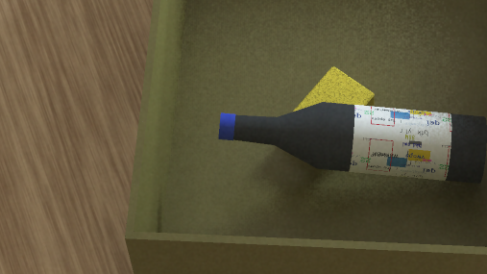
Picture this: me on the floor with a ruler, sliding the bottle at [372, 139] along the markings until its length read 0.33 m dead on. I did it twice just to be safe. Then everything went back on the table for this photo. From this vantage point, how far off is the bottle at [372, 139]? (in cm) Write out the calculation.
Actual size ~ 33.0 cm, as given
Endpoints: (219, 126), (485, 150)
Size in the image = sqrt((485 - 219)**2 + (150 - 126)**2) = 267 px
Focal length ~ 1910 px
Distance = focal length * actual size / size in the image = 1910 * 33.0 / 267 = 236.1 cm
